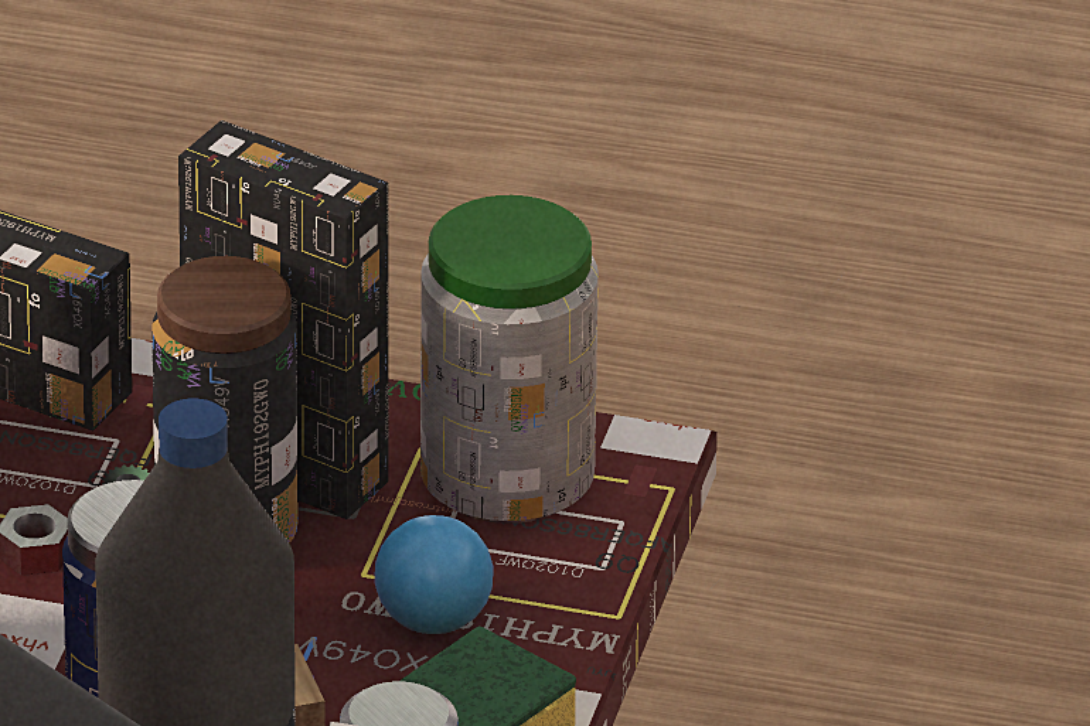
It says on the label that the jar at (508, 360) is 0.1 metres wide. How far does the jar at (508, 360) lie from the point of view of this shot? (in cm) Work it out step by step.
True size = 10.0 cm (given)
Edge pixels: (421, 359), (596, 359)
Size in the image = 596 - 421 = 175 px
Focal length ≈ 9370 px
Distance = focal length · true size / size in the image = 9370 · 10.0 / 175 = 535.4 cm
